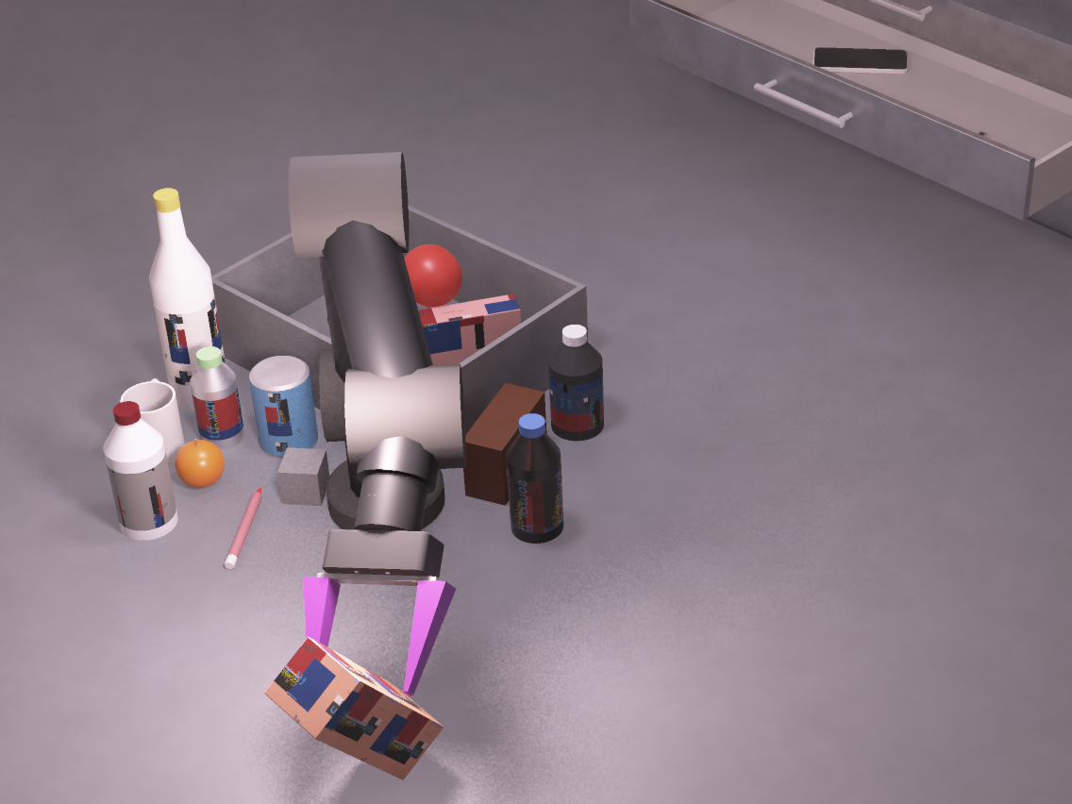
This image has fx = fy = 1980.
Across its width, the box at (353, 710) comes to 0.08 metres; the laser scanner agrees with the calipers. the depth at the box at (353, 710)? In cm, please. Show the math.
True size = 8.0 cm (from the question)
Endpoints: (333, 746), (374, 674)
Size in pixels = √((374 − 333)² + (746 − 674)²) = 83 px
Distance from the camera = focal length × true size / size in pixels = 1980 × 8.0 / 83 = 190.8 cm
